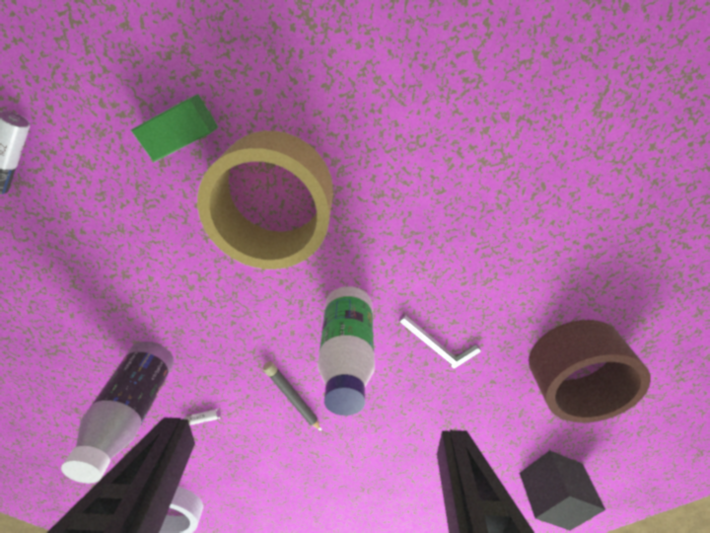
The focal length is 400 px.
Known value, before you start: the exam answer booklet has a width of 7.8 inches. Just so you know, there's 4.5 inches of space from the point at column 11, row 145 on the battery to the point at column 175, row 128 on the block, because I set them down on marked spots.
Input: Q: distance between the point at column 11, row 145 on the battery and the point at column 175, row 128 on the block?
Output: 4.5 inches
